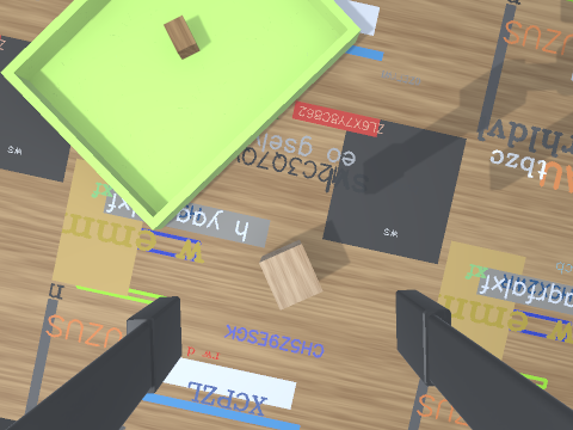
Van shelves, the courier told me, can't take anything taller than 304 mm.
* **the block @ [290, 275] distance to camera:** 209 mm
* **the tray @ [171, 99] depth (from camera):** 232 mm
